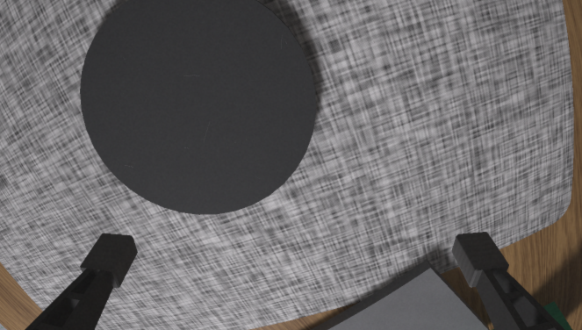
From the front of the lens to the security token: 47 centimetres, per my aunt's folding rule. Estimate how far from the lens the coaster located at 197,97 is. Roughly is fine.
13 centimetres
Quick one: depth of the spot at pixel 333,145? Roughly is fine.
14 centimetres
